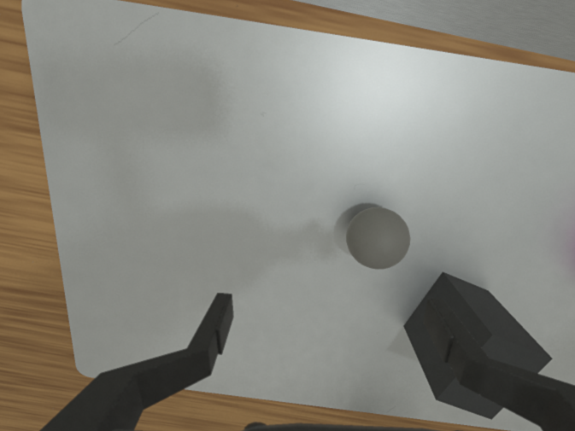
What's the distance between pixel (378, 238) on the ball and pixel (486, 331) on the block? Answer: 8.6 cm
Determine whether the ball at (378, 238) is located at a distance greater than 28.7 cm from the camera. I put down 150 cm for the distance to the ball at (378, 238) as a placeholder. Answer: Nope
